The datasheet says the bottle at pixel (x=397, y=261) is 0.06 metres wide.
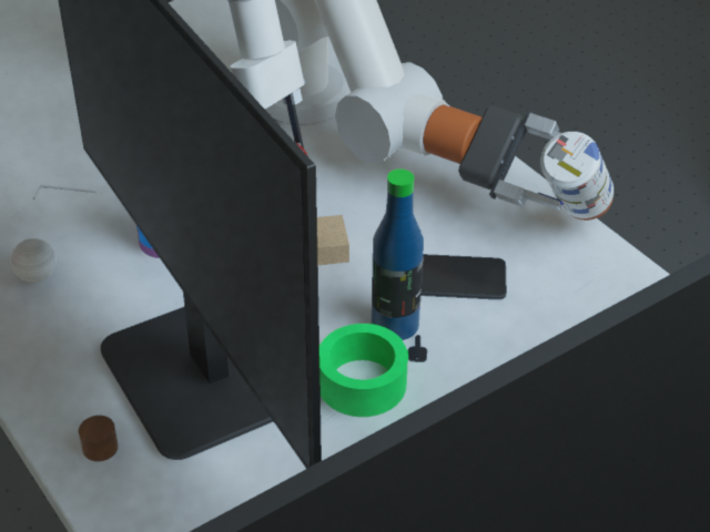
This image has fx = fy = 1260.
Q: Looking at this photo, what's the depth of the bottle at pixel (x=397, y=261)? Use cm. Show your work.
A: True size ≈ 6.0 cm, as given
Opposite edges: (373, 253), (423, 255)
Size in the image = √((423 − 373)² + (255 − 253)²) = 50 px
Depth = focal length × true size ÷ size in the image = 1260 × 6.0 ÷ 50 = 151.2 cm
